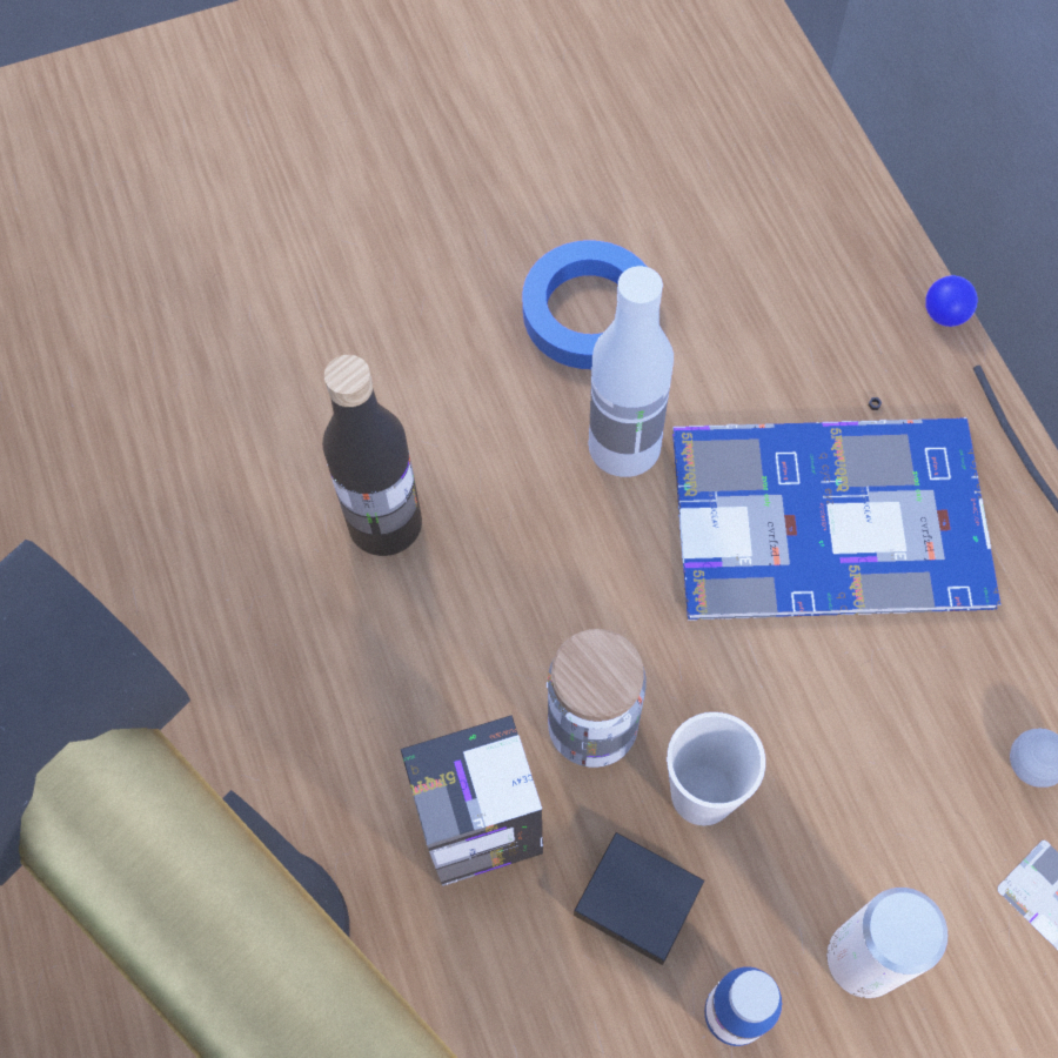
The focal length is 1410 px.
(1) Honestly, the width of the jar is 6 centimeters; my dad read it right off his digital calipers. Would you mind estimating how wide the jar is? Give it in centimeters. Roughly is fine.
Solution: 6 centimeters
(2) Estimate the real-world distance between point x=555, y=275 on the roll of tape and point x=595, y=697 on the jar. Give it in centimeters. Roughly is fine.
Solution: 39 centimeters
